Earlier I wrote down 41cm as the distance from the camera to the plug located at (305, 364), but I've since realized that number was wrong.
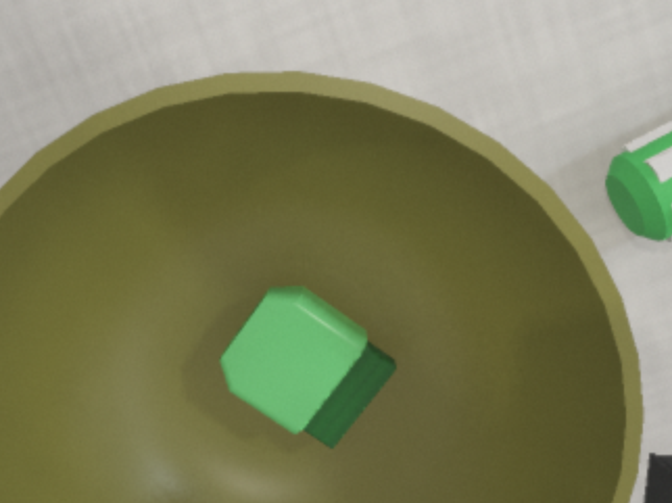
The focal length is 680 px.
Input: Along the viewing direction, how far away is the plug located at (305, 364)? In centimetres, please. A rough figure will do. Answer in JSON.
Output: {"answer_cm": 15}
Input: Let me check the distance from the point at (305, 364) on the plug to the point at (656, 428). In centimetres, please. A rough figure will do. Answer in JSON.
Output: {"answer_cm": 9}
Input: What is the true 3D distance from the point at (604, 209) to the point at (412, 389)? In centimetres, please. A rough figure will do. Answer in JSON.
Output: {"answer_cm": 6}
